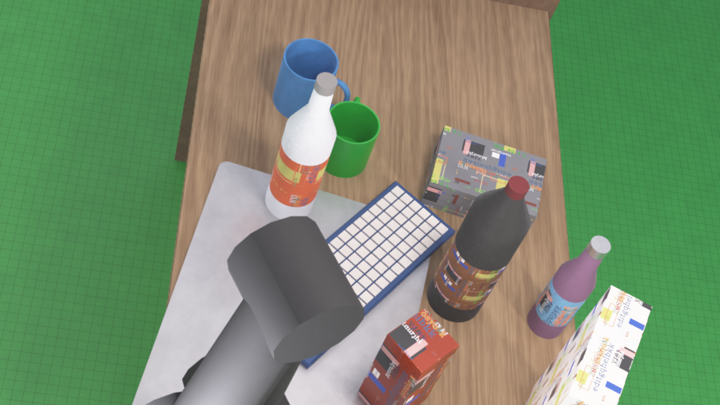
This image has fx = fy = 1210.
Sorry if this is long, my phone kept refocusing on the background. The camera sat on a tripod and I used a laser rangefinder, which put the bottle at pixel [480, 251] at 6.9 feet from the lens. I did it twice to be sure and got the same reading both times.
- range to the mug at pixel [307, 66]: 8.2 feet
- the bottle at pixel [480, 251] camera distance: 6.9 feet
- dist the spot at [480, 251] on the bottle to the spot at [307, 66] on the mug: 2.1 feet
